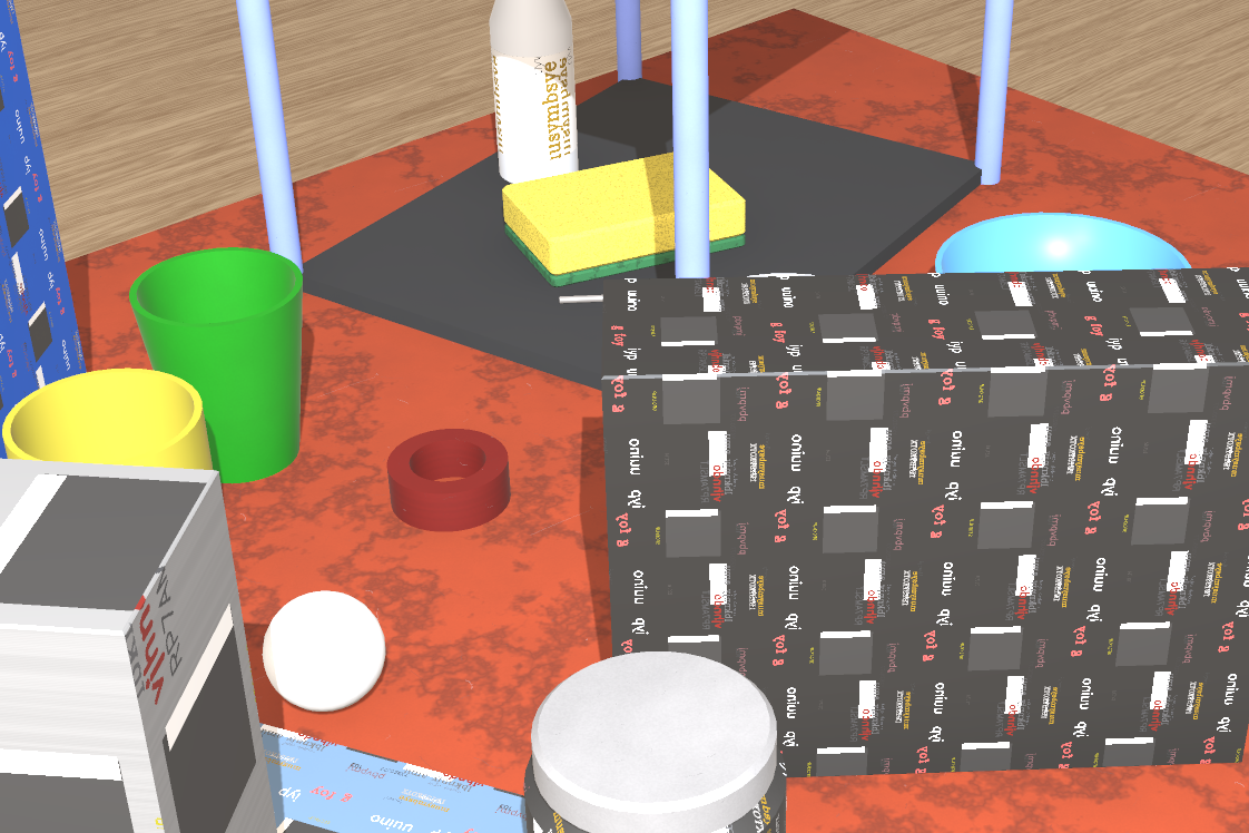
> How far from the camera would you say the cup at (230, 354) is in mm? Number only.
832
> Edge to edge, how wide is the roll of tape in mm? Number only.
50
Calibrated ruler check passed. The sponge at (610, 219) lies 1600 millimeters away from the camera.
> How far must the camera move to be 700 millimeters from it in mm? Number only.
900
